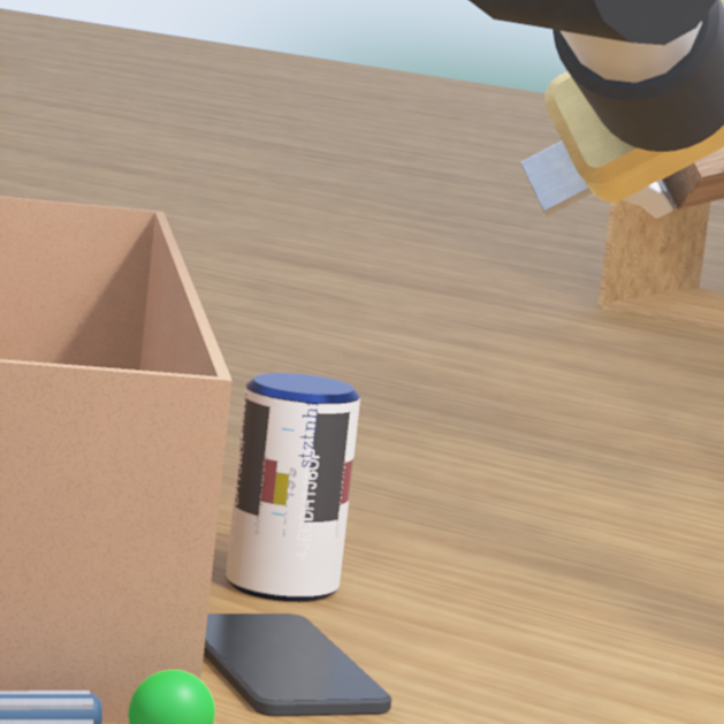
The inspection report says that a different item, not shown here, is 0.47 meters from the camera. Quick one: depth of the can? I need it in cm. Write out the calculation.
Real span ≈ 6.5 cm
Edges: (236, 481), (349, 494)
Span in the image = sqrt((349 - 236)^2 + (494 - 481)^2) = 114 px
Focal length ≈ 2530 px
Depth = focal length * real span / span in the image = 2530 * 6.5 / 114 = 144.3 cm
